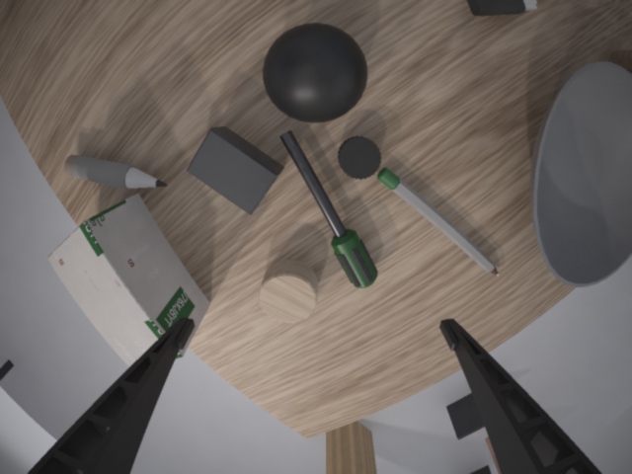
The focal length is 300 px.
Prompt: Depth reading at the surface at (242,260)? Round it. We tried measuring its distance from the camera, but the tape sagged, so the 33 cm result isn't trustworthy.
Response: 22 cm

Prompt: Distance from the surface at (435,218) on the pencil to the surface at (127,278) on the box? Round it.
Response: 21 cm

